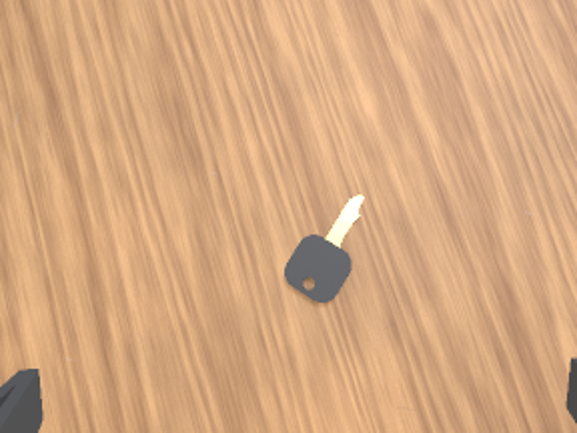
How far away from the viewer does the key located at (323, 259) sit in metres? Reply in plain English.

About 0.25 meters.

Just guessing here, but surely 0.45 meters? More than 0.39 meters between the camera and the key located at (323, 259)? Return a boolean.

false

